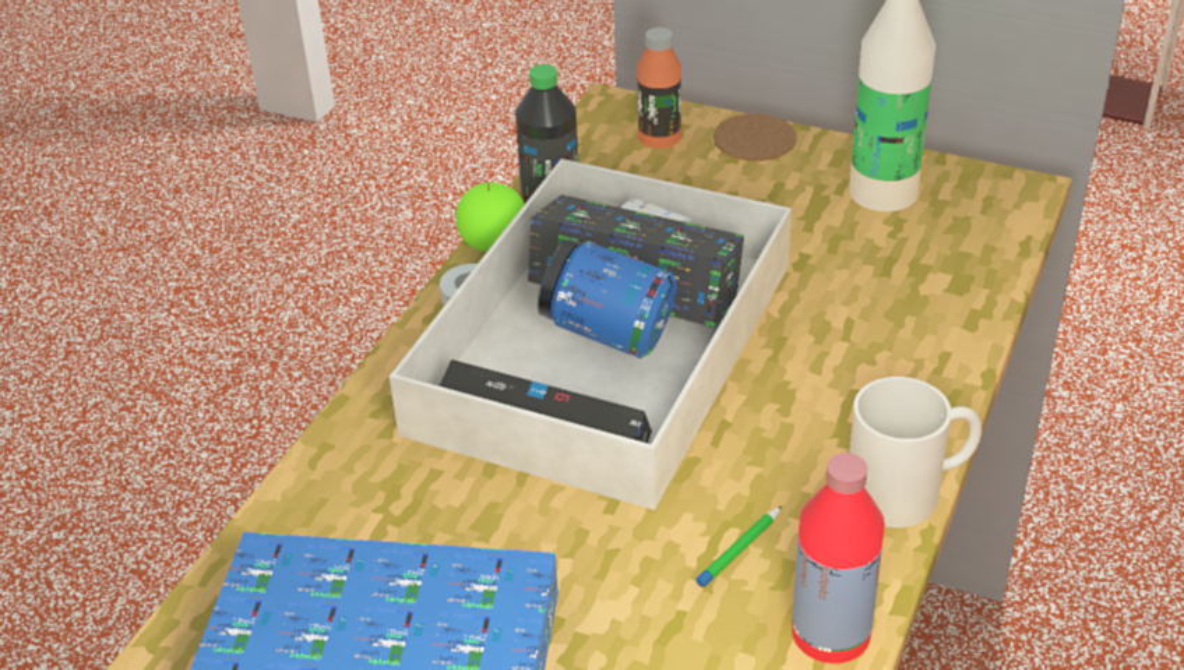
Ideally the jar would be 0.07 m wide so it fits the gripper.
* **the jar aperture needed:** 0.08 m
